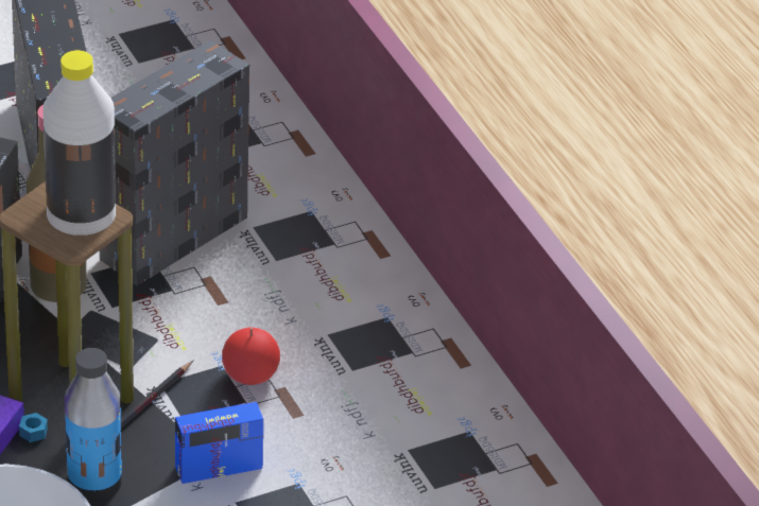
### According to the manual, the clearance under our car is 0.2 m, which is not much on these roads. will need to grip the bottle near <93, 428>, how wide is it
~0.05 m

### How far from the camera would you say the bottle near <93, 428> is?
~3.34 m

